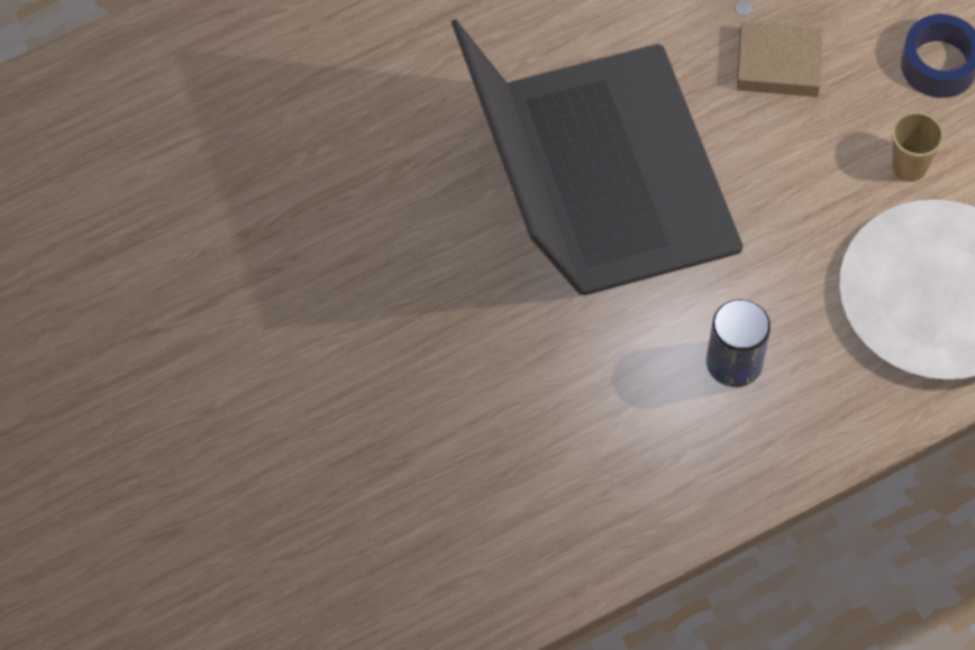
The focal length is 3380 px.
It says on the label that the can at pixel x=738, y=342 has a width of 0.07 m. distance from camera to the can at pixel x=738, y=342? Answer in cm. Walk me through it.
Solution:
Physical size = 7.0 cm (from the question)
Opposite edges: (709, 338), (766, 348)
Apparent size = √((766 - 709)² + (348 - 338)²) = 58 px
Distance = focal length × physical size / apparent size = 3380 × 7.0 / 58 = 407.9 cm
